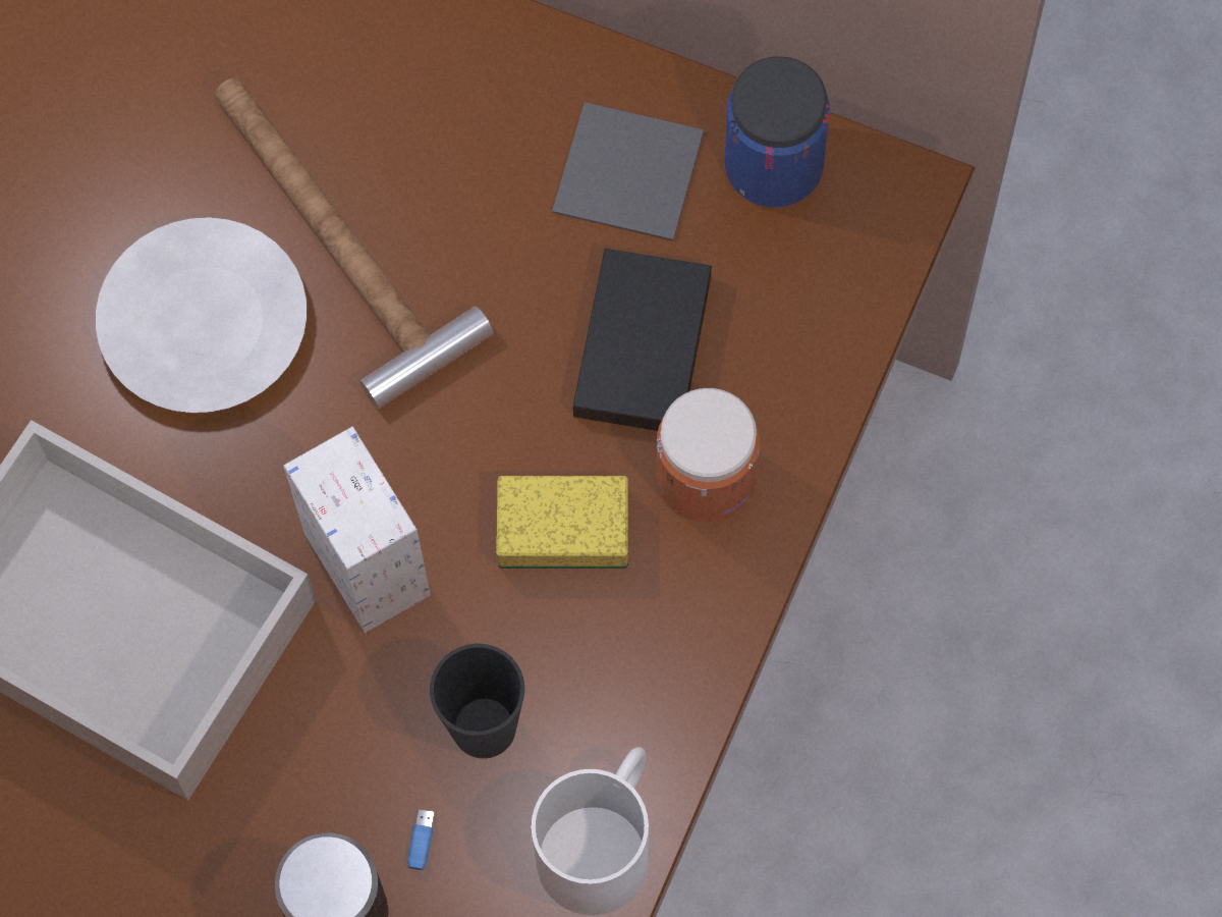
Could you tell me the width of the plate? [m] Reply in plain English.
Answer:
Just about 0.17 m.
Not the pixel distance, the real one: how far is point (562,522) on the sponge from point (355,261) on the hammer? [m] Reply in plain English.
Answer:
Around 0.28 m.
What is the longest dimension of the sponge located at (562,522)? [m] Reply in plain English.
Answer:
Maybe 0.1 m.
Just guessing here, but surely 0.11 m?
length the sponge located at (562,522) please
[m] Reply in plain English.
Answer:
Around 0.1 m long.
